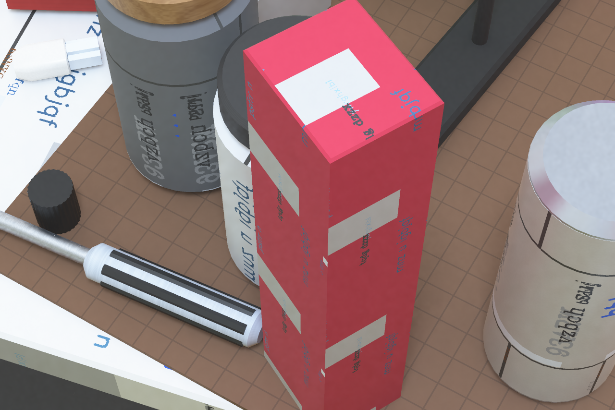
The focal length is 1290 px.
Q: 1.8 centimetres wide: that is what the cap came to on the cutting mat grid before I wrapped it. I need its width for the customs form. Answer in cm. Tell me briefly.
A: From what you told me, 1.8 centimetres.
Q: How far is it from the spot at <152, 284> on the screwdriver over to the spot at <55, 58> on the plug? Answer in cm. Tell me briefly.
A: Straight line: 12.6 centimetres.
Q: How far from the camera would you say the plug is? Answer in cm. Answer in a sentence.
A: The depth is 56.5 centimetres.
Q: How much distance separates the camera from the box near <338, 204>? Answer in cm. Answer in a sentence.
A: It's 33.9 centimetres away.
